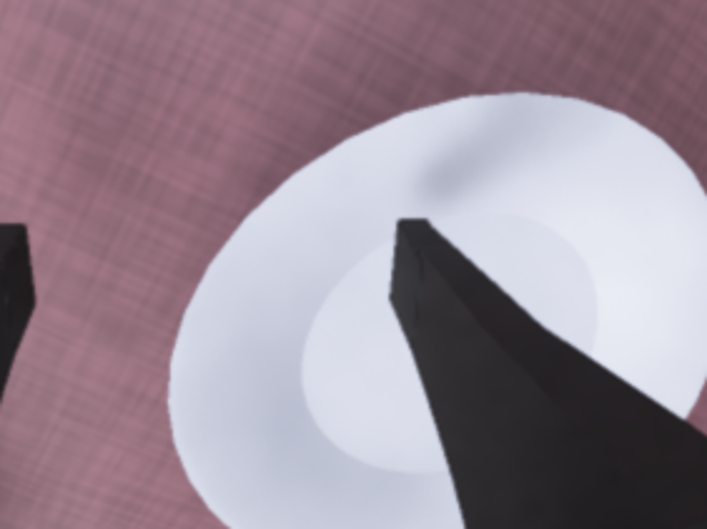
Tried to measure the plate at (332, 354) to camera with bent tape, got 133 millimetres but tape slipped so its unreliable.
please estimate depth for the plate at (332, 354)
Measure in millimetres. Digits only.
177
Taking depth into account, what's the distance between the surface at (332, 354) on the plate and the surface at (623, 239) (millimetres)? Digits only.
76
